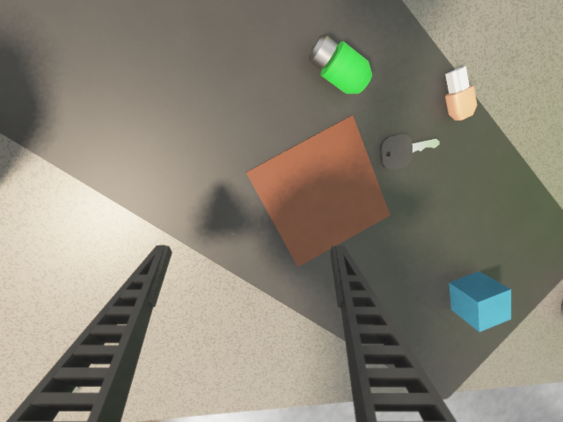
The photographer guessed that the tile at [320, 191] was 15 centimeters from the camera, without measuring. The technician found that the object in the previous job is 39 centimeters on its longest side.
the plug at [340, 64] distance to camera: 17.6 centimeters
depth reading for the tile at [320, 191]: 21.9 centimeters
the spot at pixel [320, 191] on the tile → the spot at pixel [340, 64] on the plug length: 8.7 centimeters
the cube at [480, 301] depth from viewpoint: 24.3 centimeters
